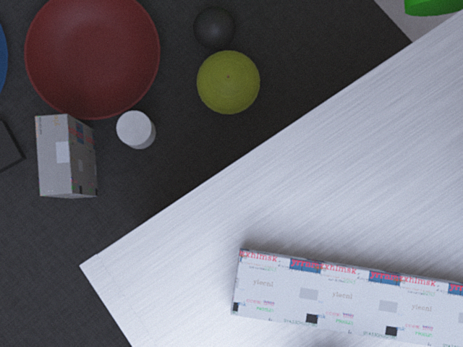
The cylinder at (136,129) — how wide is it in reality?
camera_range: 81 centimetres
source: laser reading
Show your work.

Distance ≈ 81.0 cm (from the question)
Opposite edges: (121, 116), (150, 144)
Size in pixels = √((150 − 121)² + (144 − 116)²) = 40 px
Focal length ≈ 750 px
True size = distance × size in pixels ÷ focal length = 81.0 × 40 ÷ 750 = 4.3 cm
